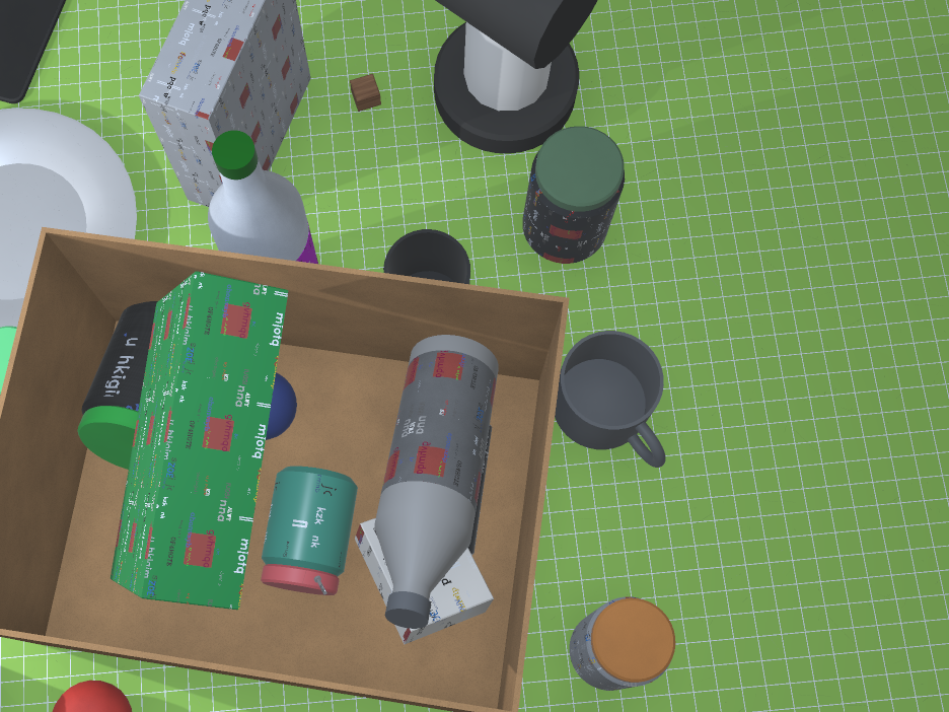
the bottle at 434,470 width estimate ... 67 mm
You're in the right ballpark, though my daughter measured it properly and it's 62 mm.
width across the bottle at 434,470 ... 62 mm
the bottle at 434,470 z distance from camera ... 823 mm
